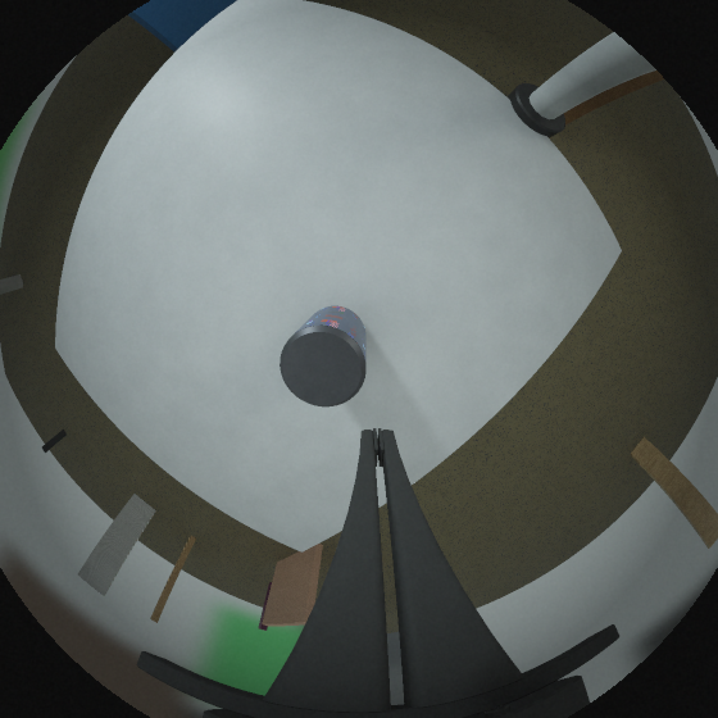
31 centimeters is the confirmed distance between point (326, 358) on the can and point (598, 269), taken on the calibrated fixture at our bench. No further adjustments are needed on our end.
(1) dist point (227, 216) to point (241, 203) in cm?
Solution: I get 1.8 centimeters.
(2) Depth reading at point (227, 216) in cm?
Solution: The depth is 19 centimeters.
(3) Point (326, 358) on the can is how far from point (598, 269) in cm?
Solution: 31 centimeters
